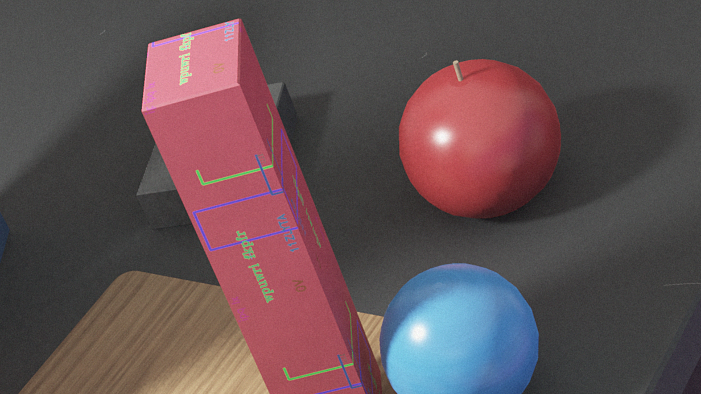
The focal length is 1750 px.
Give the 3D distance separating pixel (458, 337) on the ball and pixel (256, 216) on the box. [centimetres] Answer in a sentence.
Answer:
Measured point to point, pixel (458, 337) on the ball and pixel (256, 216) on the box are 9.8 centimeters apart.
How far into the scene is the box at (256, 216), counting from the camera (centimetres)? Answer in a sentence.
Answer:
The depth at the box at (256, 216) is 67.2 centimeters.
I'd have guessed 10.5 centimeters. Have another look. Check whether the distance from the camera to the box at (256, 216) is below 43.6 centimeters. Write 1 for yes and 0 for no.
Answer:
0
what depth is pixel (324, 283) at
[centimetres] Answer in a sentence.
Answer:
Pixel (324, 283) sits 70.2 centimeters from the camera.
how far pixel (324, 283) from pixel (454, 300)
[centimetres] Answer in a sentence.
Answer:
The vector from pixel (324, 283) to pixel (454, 300) has a length of 5.3 centimeters.
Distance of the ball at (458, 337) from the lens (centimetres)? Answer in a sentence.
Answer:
Seen from the camera, the ball at (458, 337) lies at a depth of 70.3 centimeters.
